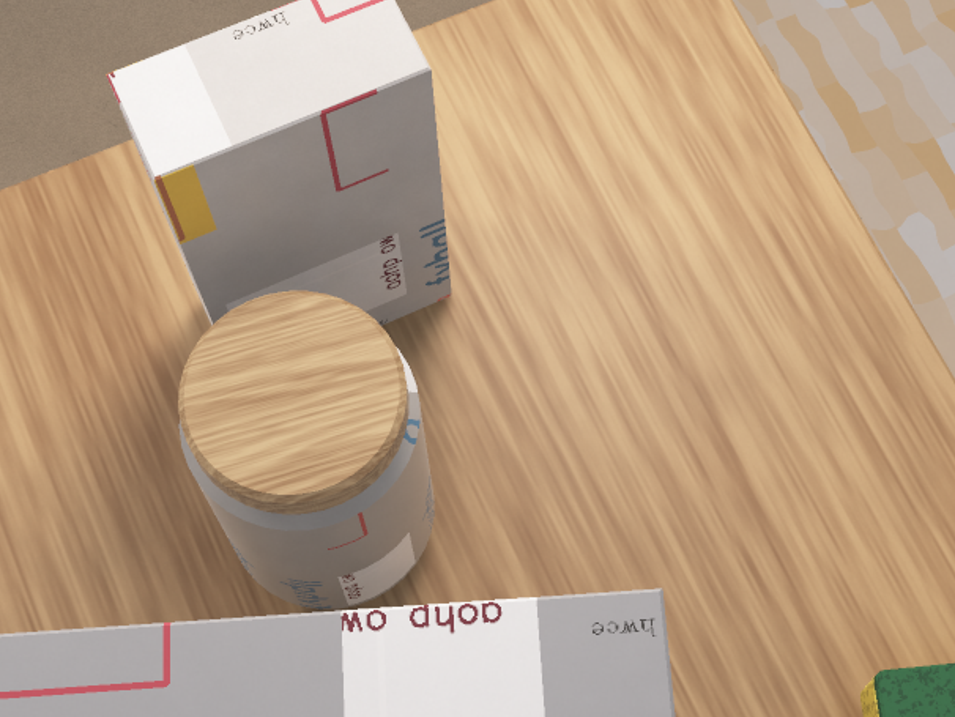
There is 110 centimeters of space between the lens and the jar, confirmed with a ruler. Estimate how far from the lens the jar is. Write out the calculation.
Distance = 110.0 cm (from the question)
So the depth is 110.0 cm.
